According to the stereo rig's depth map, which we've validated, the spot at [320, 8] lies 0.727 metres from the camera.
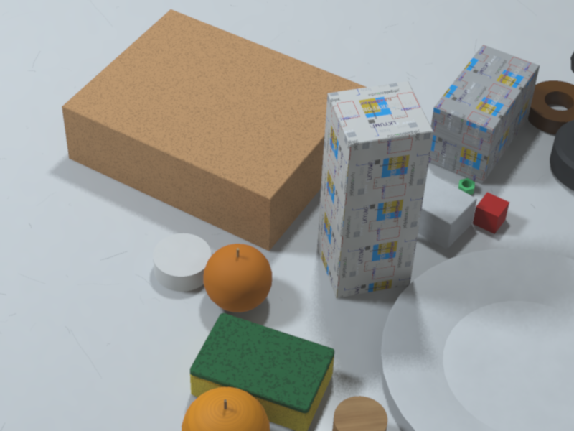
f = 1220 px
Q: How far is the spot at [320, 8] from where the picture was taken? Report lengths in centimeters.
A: 72.7 centimetres
